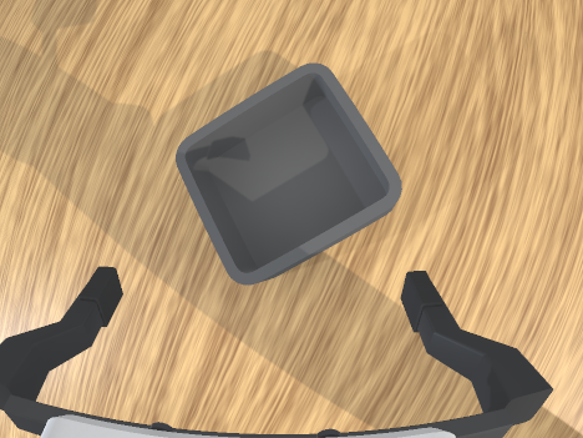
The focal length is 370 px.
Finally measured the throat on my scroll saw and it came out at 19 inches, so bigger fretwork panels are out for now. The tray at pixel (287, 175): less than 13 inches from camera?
Yes.
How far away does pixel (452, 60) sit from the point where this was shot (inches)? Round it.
9 inches.
